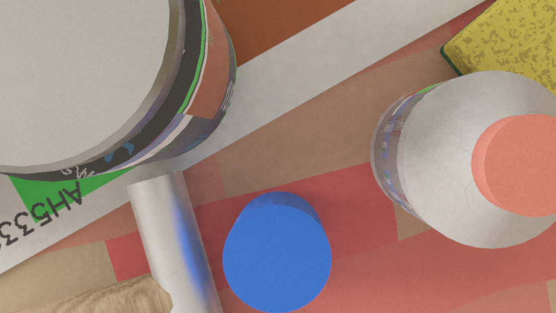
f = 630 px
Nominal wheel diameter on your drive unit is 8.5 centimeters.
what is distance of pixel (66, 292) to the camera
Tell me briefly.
I'd say 31.4 centimeters.
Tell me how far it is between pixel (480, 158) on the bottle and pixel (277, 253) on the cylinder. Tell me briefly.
It's about 9.8 centimeters.
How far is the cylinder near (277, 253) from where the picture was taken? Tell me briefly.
Close to 25.2 centimeters.
